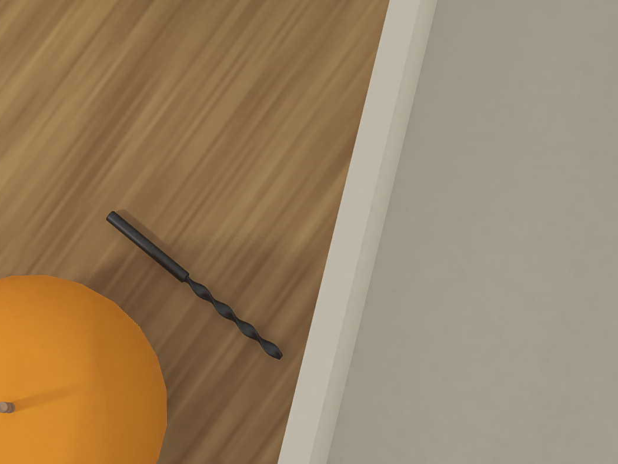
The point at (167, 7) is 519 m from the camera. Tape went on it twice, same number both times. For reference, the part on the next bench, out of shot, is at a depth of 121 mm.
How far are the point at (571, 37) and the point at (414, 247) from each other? 68 mm.
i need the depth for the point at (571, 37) 512 mm.
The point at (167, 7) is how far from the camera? About 519 mm, going by the photo. Is 519 m a typo?
